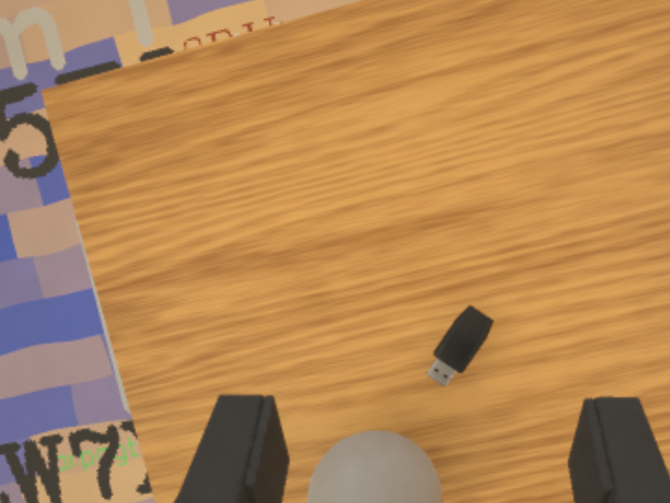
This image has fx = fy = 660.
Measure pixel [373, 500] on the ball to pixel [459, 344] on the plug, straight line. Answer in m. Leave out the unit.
0.058
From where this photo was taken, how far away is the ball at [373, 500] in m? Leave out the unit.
0.186
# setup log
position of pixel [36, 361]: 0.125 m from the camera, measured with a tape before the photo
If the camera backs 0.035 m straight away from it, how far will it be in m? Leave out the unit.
0.16
